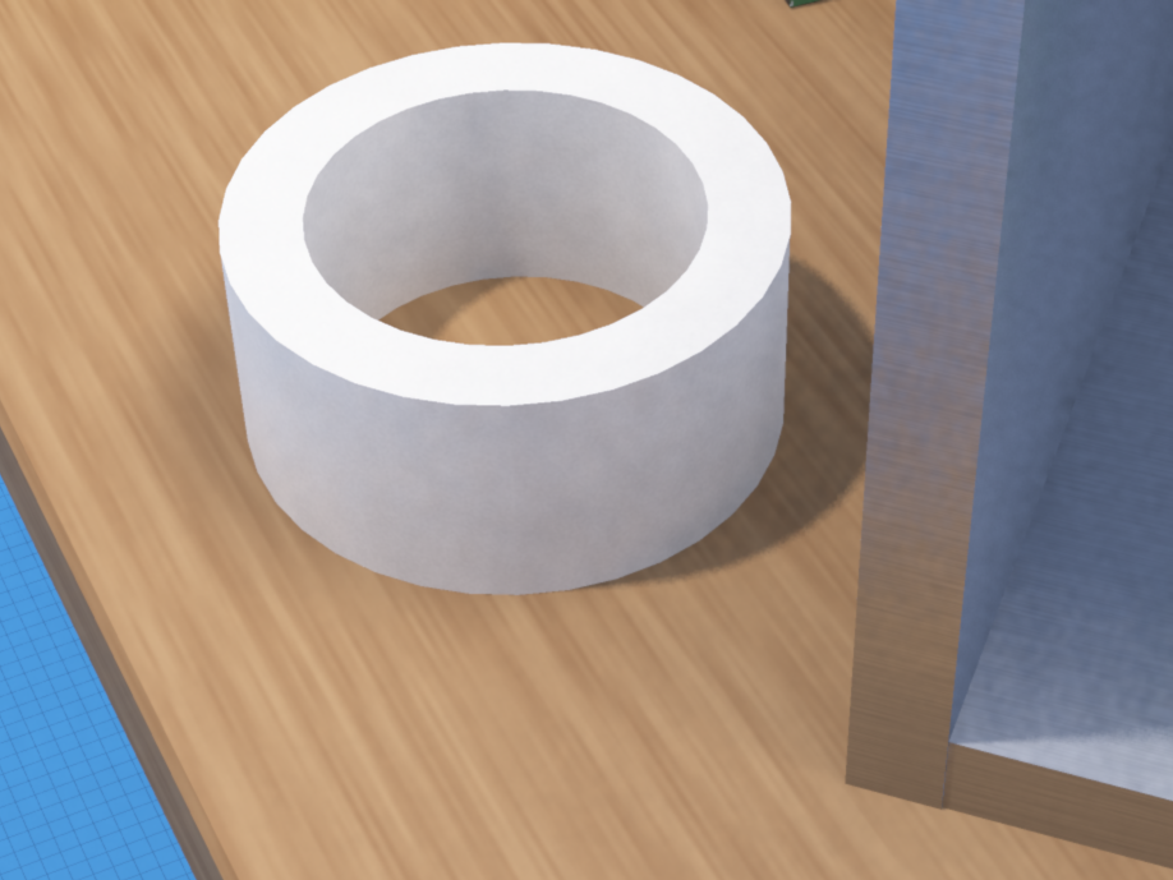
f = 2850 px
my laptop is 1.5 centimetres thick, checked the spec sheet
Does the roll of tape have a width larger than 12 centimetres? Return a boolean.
False
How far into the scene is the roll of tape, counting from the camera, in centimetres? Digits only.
50
